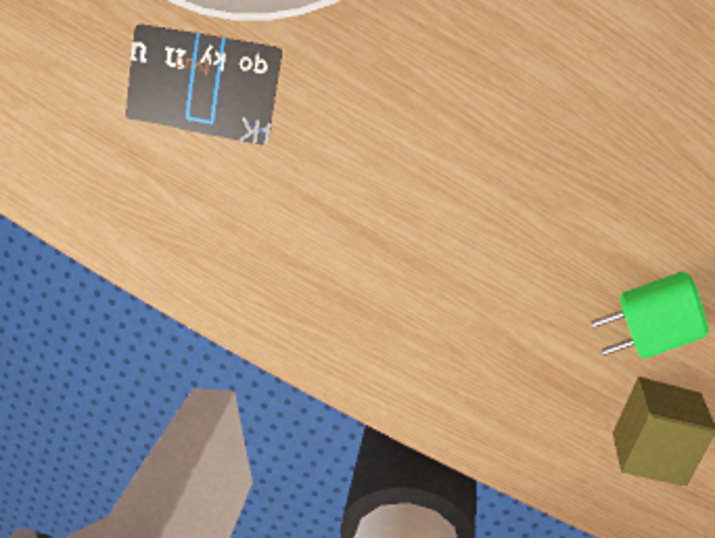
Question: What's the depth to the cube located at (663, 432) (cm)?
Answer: about 39 cm

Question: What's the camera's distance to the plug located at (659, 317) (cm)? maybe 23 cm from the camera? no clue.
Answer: about 38.2 cm

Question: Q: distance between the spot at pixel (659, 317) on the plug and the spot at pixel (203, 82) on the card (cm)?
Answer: about 27.5 cm

